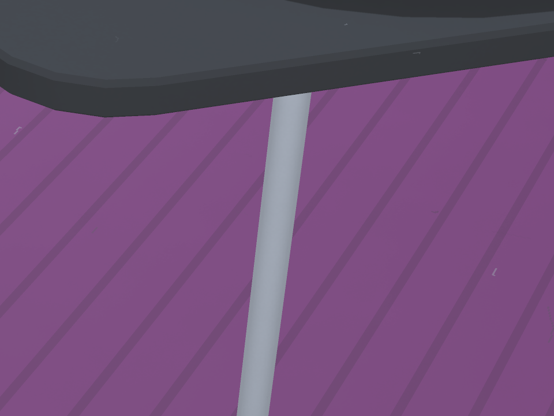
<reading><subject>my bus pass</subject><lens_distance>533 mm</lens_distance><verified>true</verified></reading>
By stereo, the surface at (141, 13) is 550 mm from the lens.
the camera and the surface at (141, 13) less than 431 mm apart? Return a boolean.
false
